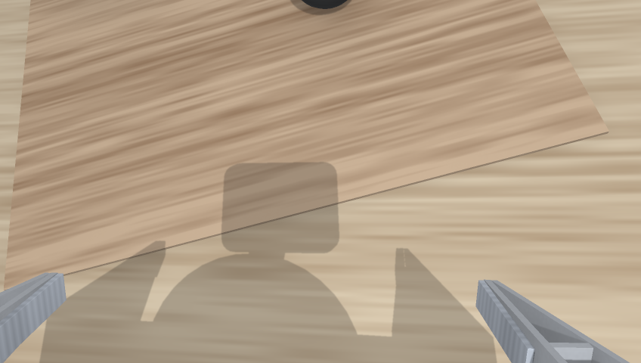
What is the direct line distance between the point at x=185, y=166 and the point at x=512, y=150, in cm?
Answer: ~15.7 cm.
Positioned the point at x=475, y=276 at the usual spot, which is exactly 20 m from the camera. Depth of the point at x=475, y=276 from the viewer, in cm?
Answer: That 20 m doesn't fit this picture. I'd estimate 20.2 cm.
